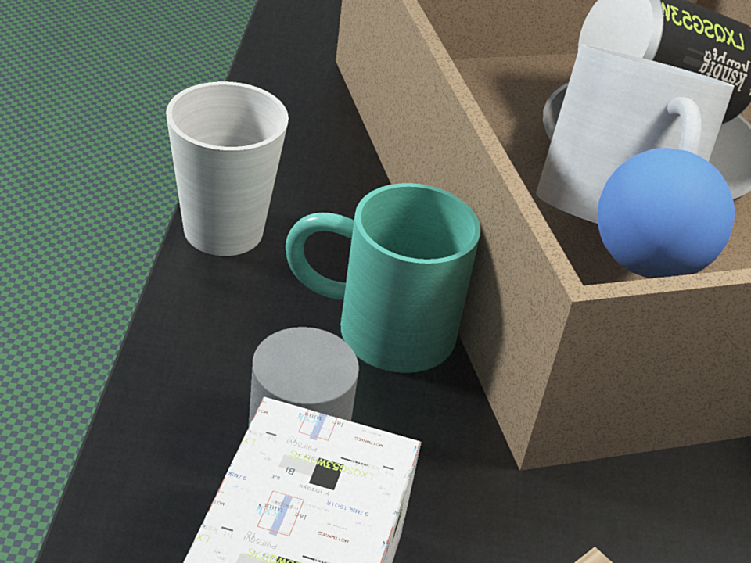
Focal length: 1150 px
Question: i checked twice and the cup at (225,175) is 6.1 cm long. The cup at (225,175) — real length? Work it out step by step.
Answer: Real size: about 6.1 cm (your figure)
There's nothing to calculate: the length is 6.1 cm.
